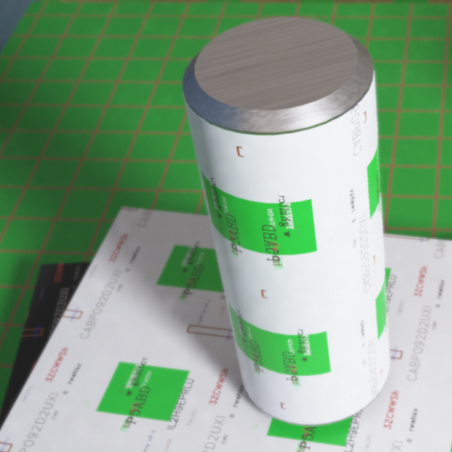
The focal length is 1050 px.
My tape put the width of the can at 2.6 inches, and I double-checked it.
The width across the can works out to 2.6 inches.
